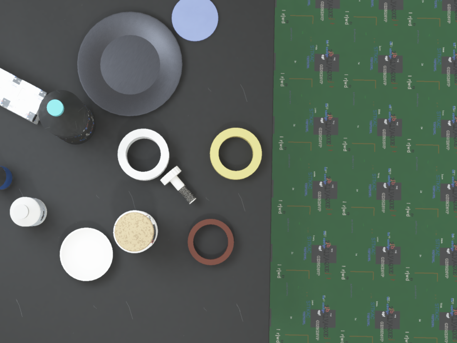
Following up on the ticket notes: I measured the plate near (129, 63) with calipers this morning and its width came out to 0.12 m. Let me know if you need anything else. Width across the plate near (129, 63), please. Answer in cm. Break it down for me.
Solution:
Real span = 12.0 cm (as stated)
No estimate is needed, so the answer is 12.0 cm.
